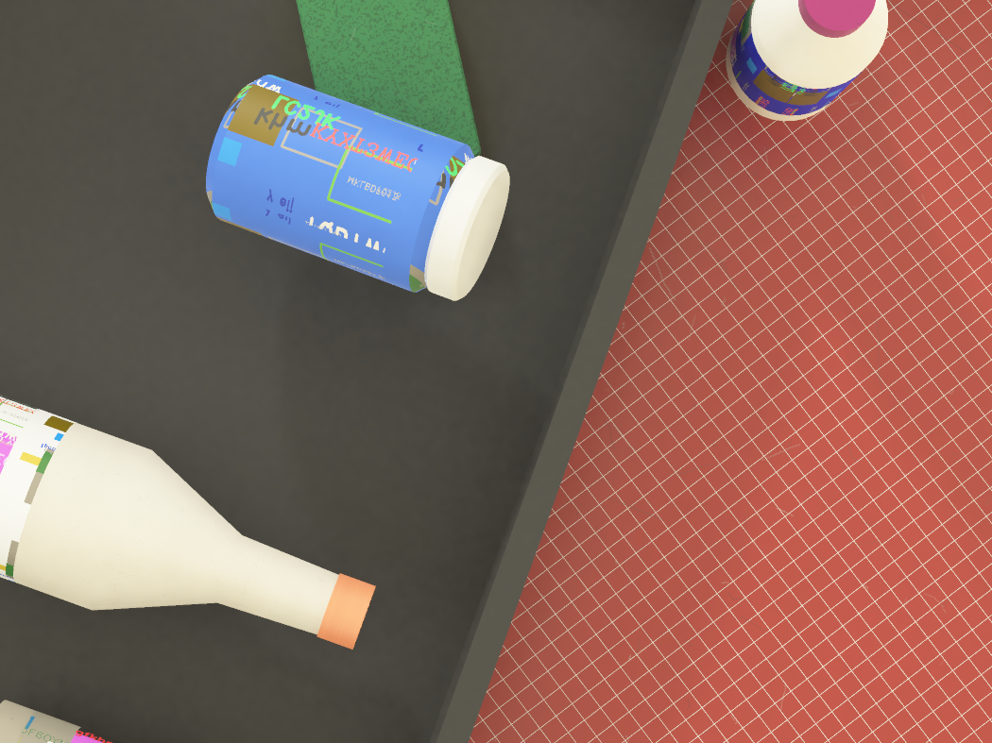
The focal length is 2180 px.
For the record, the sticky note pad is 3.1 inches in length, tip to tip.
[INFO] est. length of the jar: 5.1 inches.
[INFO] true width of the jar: 2.6 inches.
